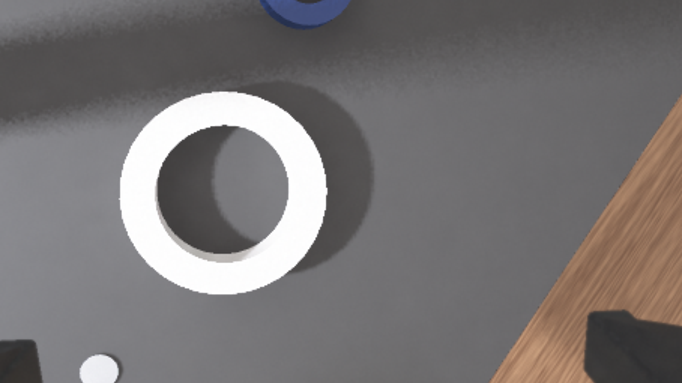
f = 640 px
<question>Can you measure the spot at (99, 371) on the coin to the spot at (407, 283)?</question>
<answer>19 cm</answer>
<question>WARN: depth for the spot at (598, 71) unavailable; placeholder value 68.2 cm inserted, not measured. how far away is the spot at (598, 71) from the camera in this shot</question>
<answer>42 cm</answer>
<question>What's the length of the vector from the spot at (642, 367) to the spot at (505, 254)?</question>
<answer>32.3 cm</answer>
